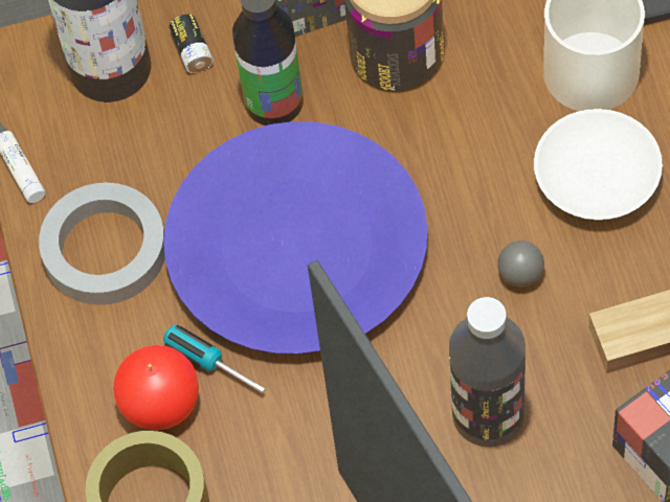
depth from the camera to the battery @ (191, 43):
2.3 metres
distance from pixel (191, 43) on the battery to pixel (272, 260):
0.2 metres
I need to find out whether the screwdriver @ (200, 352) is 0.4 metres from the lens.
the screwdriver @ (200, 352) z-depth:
2.2 metres
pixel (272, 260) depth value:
2.2 metres
